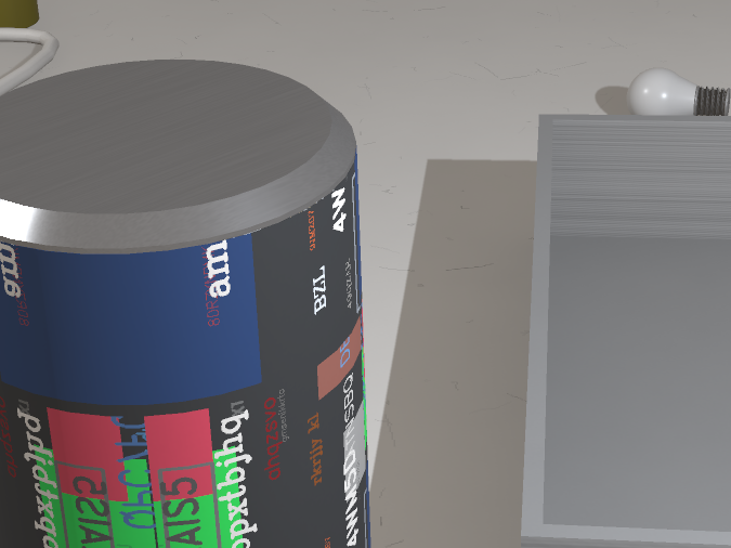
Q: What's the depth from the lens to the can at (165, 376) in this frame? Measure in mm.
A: 277
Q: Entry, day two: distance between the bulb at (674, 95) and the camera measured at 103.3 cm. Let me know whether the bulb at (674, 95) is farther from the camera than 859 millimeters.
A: Yes.
